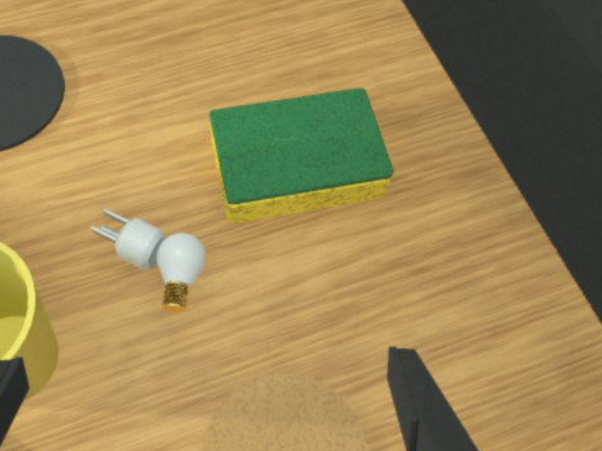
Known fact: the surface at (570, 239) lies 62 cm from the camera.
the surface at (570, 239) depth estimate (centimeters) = 62
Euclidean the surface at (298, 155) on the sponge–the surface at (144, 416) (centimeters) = 16.6
